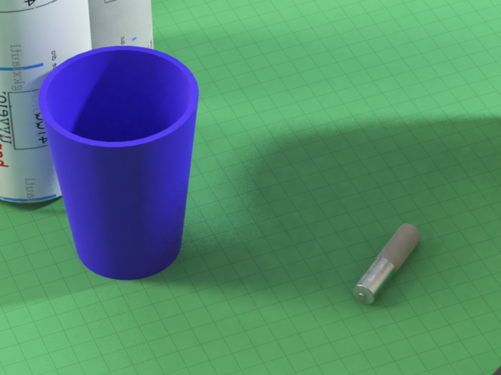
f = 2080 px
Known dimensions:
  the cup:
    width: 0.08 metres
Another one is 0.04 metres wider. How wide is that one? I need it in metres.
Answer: 0.12
